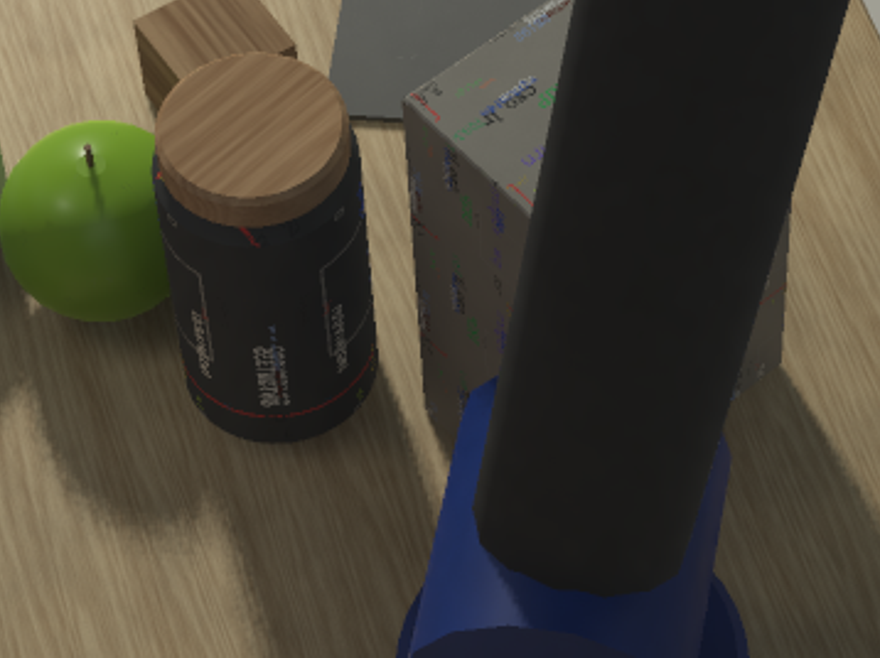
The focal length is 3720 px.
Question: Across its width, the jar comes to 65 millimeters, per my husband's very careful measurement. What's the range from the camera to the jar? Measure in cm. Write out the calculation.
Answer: Physical span = 6.5 cm (as stated)
Edges: (165, 257), (368, 239)
Span in the image = sqrt((368 - 165)^2 + (257 - 239)^2) = 204 px
Distance = focal length * physical span / span in the image = 3720 * 6.5 / 204 = 118.5 cm
